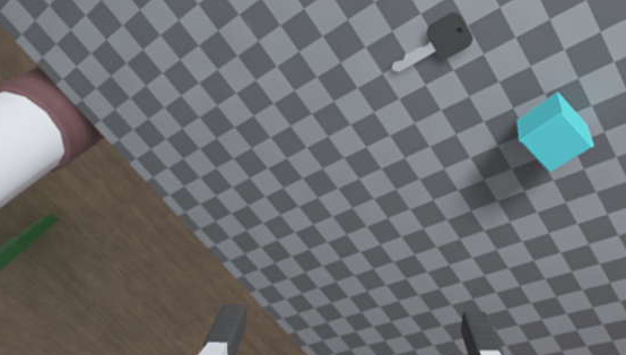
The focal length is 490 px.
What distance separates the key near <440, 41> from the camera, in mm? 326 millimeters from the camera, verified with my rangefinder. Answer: 326 millimeters.
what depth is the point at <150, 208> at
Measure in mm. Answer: 1523 millimeters from the camera.
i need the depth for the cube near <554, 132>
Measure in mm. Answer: 305 millimeters from the camera.
